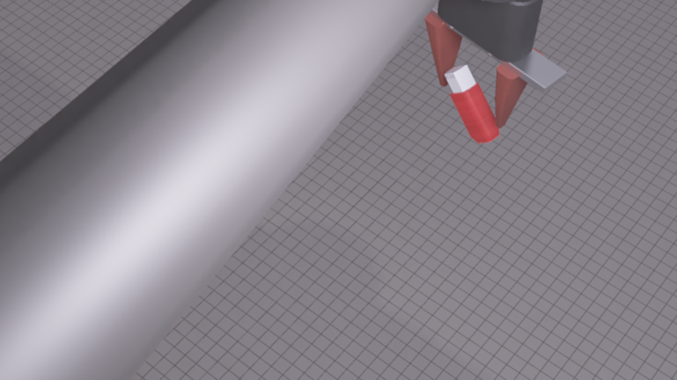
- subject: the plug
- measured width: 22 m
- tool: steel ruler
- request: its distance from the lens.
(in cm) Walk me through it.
22 m can't be right, so I'll go by the picture.
Real size ≈ 2.2 cm
Edge pixels: (457, 111), (485, 97)
Size in the image = √((485 - 457)² + (111 - 97)²) = 31 px
Focal length ≈ 1070 px
Depth = focal length × real size / size in the image = 1070 × 2.2 / 31 = 75.9 cm
